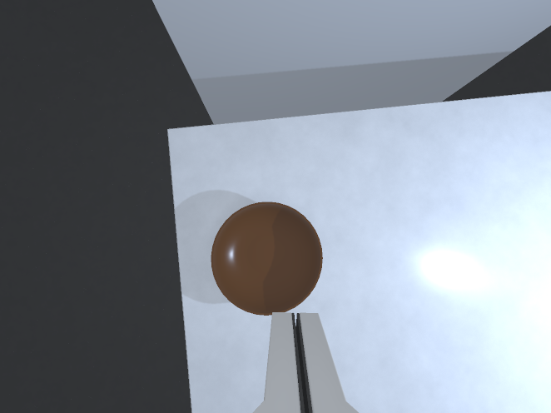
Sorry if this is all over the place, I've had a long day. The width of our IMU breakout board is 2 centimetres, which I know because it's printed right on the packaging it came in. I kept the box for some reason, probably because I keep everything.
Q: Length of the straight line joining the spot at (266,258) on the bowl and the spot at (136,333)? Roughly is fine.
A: ~130 centimetres
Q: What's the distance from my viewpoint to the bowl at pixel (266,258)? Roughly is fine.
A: ~39 centimetres
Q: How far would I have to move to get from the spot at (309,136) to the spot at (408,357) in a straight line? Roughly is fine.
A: ~43 centimetres
